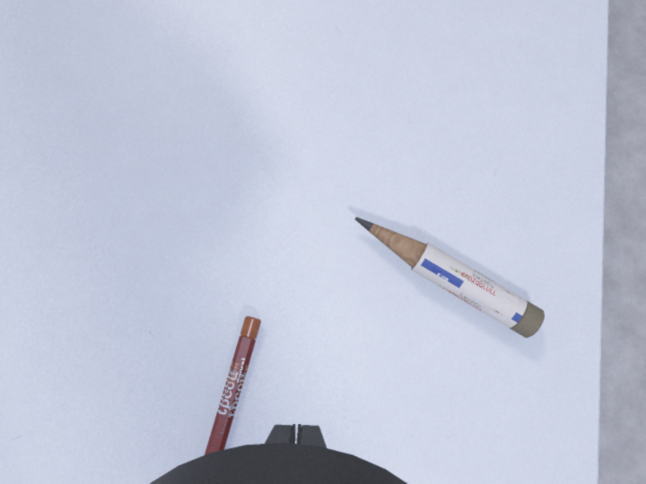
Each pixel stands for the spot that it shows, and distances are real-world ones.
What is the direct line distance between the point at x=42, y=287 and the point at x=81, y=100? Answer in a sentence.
It comes to 117 millimetres.

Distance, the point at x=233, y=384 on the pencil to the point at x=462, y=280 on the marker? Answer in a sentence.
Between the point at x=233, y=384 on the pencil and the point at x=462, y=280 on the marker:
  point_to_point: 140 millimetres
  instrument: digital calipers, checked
I'll go with the given 140 millimetres.

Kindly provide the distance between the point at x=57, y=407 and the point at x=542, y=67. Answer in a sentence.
It comes to 360 millimetres.

